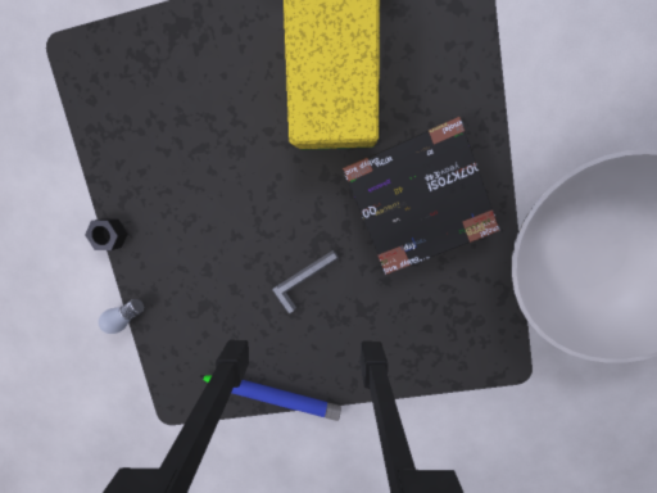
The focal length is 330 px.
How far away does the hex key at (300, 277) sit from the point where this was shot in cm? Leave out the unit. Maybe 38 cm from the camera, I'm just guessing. 28
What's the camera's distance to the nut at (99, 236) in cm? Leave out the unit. 29.1
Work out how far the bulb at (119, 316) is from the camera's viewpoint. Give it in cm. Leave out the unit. 28.8
